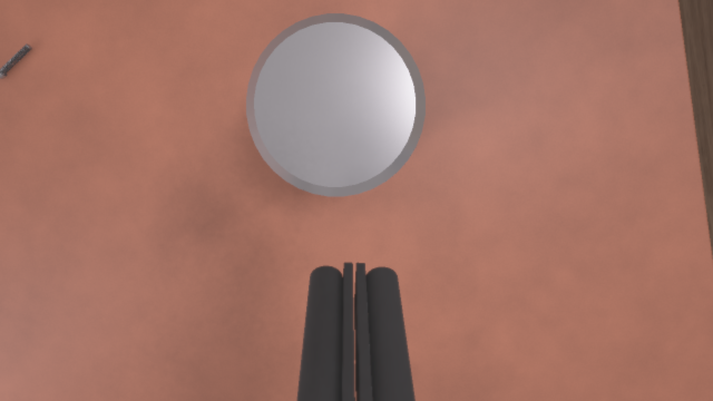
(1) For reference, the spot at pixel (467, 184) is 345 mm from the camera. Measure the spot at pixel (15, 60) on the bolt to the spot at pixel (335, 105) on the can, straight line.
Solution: The vector from the spot at pixel (15, 60) on the bolt to the spot at pixel (335, 105) on the can has a length of 291 mm.
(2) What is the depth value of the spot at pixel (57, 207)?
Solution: The depth of the spot at pixel (57, 207) is 359 mm.
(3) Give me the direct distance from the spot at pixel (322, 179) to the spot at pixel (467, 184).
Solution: As the crow flies, the spot at pixel (322, 179) to the spot at pixel (467, 184) is 175 mm.
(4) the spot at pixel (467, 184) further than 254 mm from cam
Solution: yes
